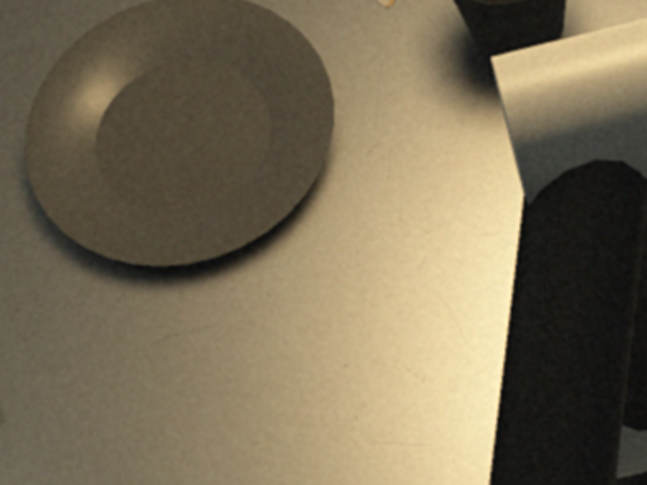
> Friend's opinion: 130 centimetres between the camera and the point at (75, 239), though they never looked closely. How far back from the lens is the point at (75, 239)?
163.7 centimetres
